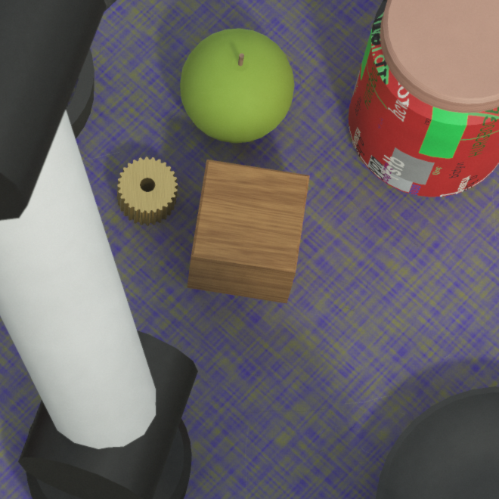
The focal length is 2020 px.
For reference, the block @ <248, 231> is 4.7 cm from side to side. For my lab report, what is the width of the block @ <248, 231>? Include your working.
Actual size ~ 4.7 cm (given)
Answer: 4.7 cm
